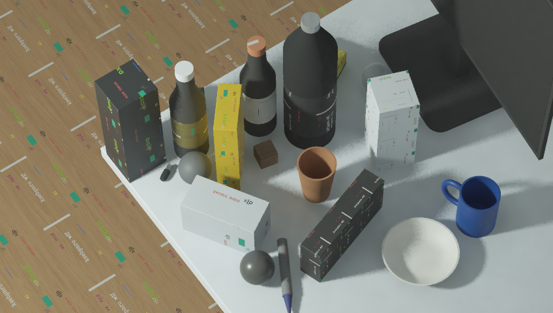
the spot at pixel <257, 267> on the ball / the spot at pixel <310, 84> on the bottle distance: 0.3m
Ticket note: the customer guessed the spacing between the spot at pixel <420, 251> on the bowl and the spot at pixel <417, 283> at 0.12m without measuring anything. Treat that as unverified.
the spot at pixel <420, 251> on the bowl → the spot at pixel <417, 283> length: 0.08m
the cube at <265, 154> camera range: 2.9m
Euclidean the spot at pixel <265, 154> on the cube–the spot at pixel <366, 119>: 0.18m
